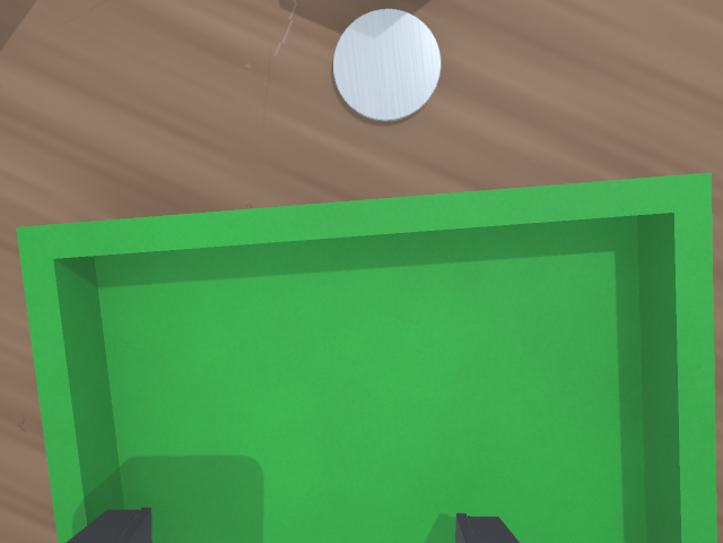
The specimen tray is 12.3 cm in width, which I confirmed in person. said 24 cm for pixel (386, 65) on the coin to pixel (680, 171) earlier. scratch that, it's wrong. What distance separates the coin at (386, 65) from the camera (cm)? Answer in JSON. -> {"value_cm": 11.4}
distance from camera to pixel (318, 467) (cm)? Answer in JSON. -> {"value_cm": 12.2}
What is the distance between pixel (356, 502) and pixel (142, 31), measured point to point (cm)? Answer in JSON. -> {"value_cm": 12.1}
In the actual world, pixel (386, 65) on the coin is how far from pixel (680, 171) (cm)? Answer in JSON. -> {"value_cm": 7}
